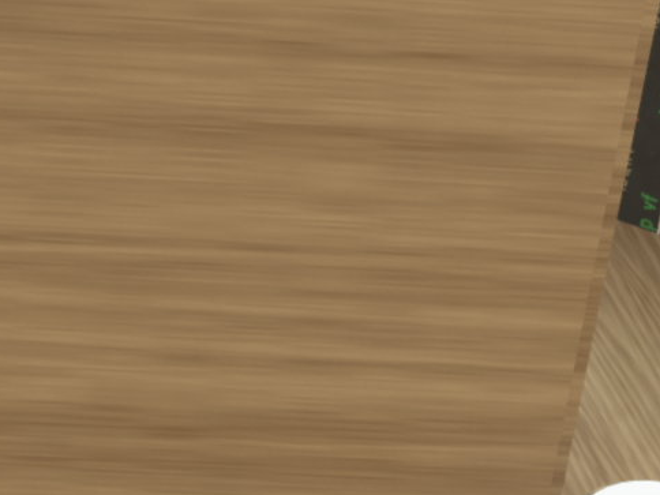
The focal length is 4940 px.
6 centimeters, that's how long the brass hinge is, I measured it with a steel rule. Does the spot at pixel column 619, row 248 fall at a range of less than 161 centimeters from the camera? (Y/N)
N
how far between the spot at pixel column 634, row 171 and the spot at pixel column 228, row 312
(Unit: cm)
49 centimeters
